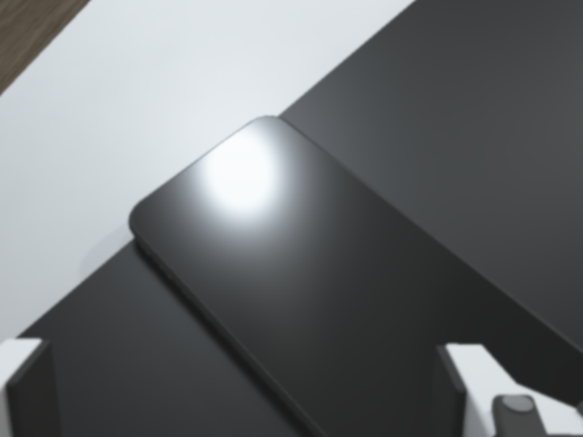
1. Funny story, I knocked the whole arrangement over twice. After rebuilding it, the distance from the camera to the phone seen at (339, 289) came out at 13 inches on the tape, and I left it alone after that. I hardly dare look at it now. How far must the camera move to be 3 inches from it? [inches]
10
